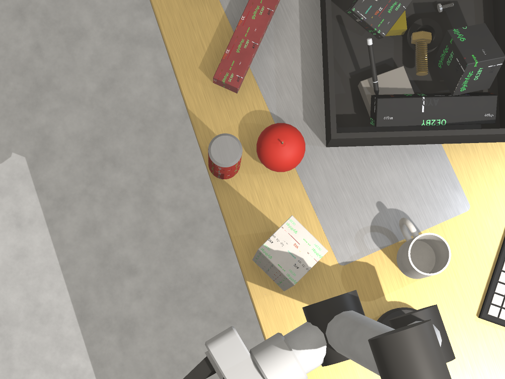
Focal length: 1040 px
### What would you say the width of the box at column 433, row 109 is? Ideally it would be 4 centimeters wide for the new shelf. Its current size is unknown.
5 centimeters

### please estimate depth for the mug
172 centimeters

